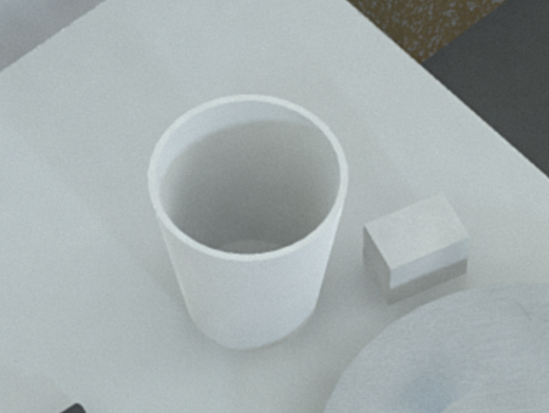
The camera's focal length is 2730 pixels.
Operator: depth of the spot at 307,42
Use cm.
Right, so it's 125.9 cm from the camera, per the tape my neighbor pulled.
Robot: 125.9 cm.
